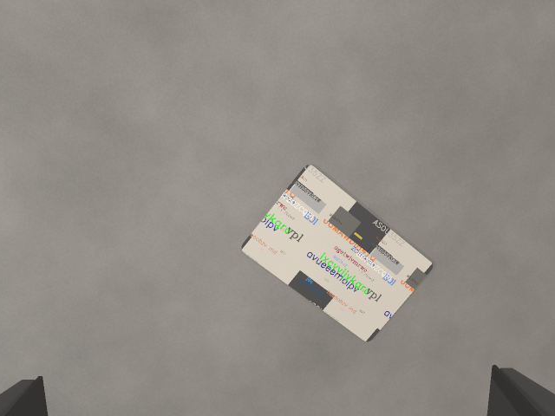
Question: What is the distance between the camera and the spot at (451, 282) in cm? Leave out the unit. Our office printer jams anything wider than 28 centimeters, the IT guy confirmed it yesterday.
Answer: 23.4

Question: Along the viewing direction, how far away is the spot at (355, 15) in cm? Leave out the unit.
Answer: 20.4

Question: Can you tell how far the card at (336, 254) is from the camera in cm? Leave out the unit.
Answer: 22.4

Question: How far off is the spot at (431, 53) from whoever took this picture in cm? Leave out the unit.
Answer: 21.1

